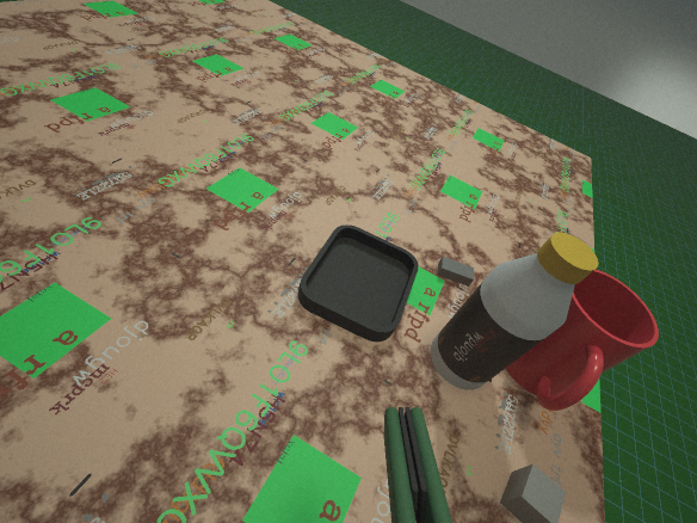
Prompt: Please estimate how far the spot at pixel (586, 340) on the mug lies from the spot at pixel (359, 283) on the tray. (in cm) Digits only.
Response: 18.4

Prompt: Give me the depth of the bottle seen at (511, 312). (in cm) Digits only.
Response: 21.9

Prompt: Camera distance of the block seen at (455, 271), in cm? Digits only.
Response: 36.2

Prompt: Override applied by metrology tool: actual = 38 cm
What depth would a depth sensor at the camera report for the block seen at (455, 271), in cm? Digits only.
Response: 38

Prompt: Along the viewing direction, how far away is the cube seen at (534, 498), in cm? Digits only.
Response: 23

